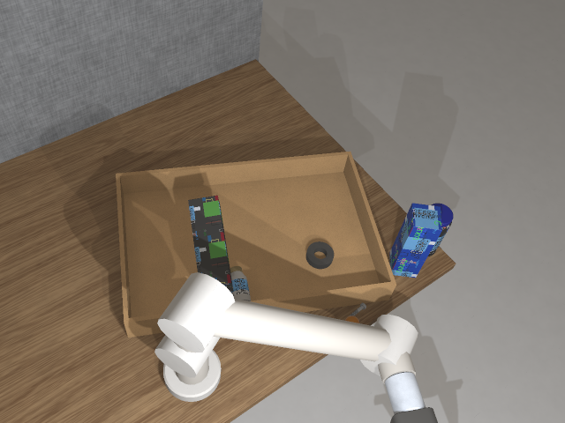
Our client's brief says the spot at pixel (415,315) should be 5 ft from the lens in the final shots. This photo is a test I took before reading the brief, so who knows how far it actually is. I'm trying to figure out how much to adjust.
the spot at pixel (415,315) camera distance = 6.8 ft
